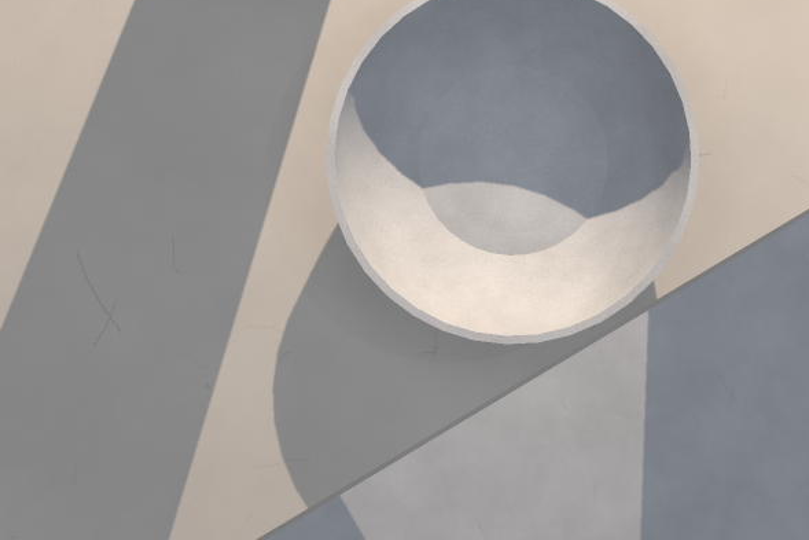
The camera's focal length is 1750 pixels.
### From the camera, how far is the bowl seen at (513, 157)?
around 670 mm

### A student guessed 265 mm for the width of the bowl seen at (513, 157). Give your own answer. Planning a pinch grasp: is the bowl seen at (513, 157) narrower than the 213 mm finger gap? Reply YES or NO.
YES

